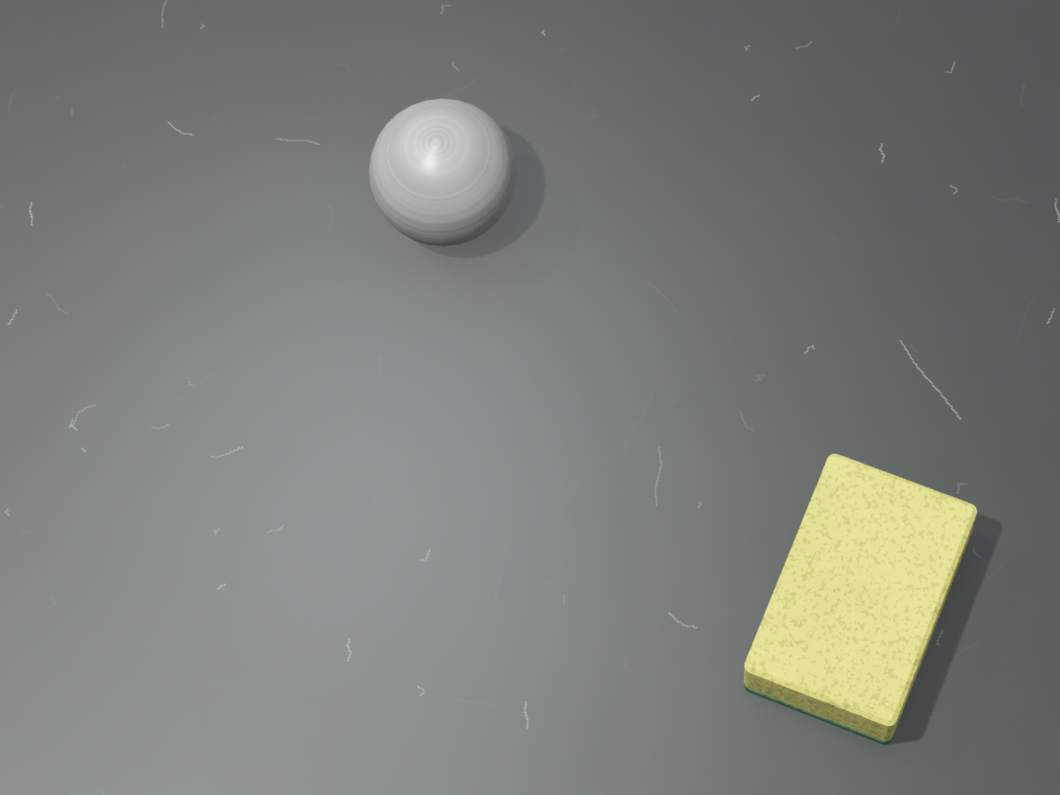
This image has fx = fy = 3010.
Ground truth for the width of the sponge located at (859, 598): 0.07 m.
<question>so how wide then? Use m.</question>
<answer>0.07 m</answer>
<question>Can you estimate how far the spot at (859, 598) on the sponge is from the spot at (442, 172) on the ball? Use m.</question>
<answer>0.27 m</answer>
